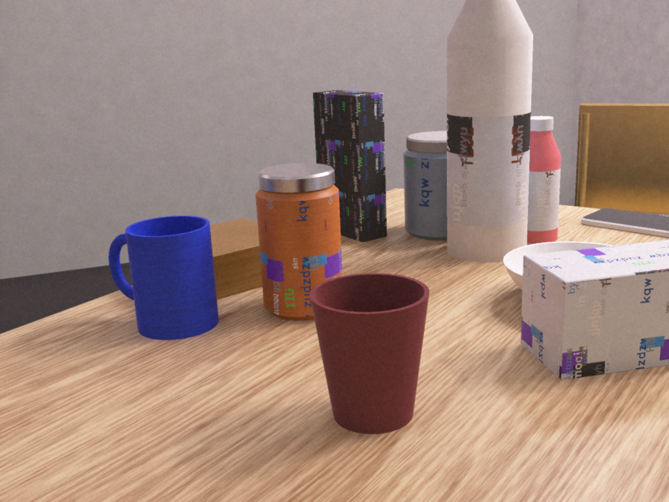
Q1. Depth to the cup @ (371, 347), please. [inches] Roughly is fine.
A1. approx. 18 inches

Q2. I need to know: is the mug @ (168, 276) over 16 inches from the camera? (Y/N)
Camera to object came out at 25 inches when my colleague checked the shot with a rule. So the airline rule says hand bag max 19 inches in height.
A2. Y

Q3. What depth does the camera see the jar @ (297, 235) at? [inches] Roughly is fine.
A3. approx. 26 inches

